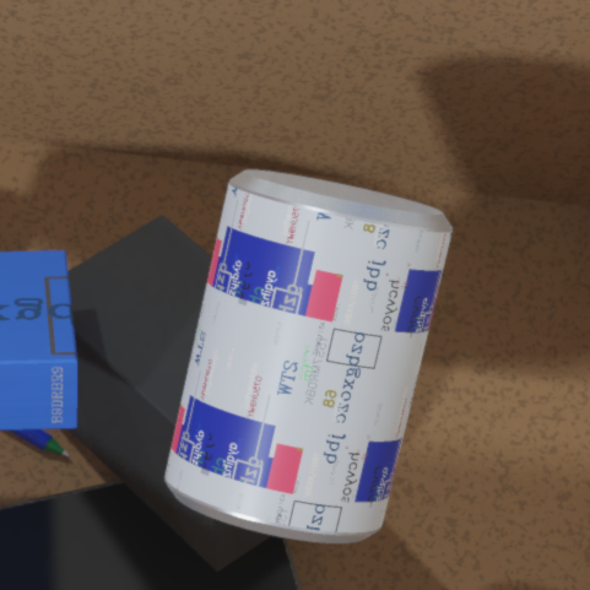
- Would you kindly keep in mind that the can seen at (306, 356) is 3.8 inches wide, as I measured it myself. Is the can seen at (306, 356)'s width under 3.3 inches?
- No
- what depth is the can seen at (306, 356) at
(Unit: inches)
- About 40.1 inches
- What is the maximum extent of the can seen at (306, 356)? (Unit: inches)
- About 6.1 inches
